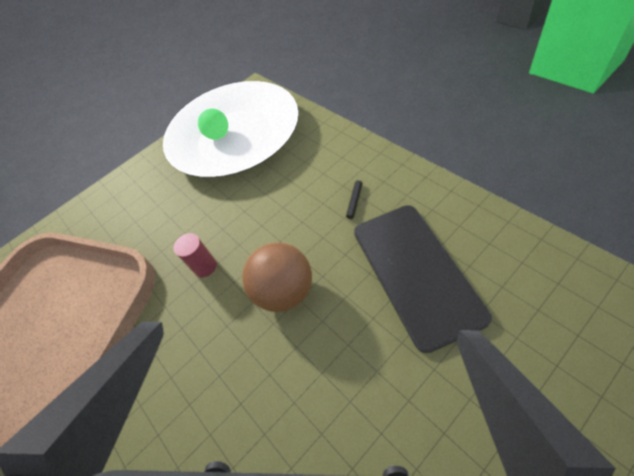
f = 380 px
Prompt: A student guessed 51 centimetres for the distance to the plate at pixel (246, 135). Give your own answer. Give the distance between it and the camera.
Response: 53.6 centimetres.

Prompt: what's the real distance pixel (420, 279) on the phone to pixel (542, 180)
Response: 100.8 centimetres.

